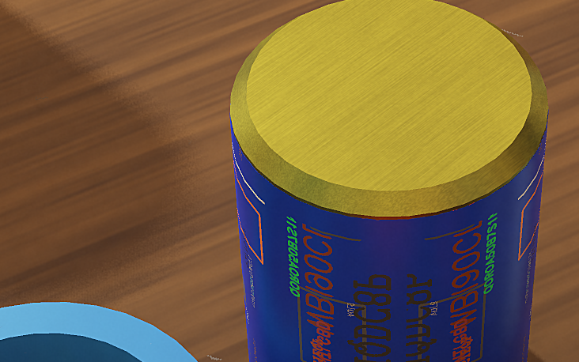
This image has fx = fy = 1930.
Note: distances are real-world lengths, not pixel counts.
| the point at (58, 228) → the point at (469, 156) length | 0.178 m |
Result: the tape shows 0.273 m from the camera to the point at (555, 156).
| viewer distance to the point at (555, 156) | 0.273 m |
